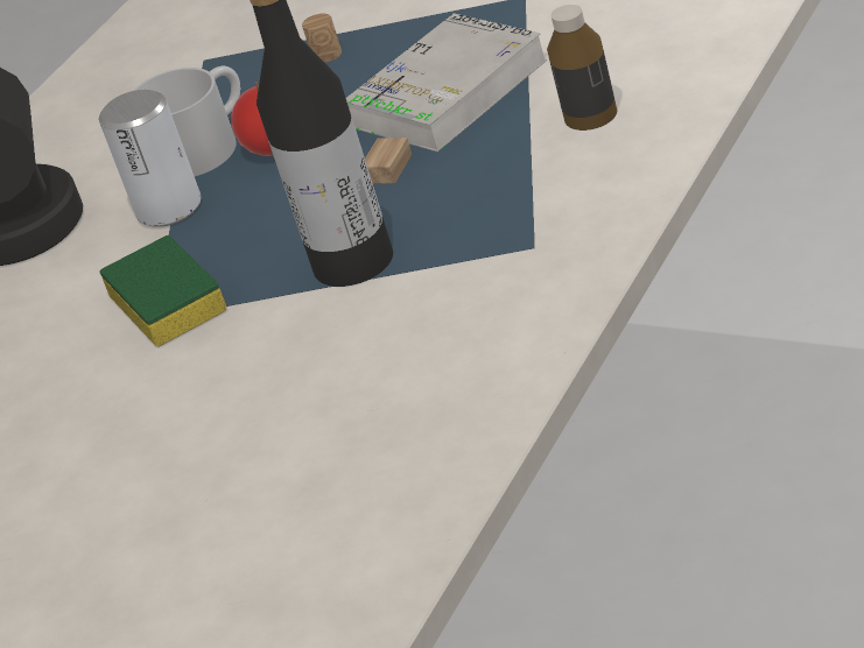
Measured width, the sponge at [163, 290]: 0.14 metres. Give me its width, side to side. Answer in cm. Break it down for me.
Physical span = 14.0 cm (as stated)
No estimate is needed, so the answer is 14.0 cm.
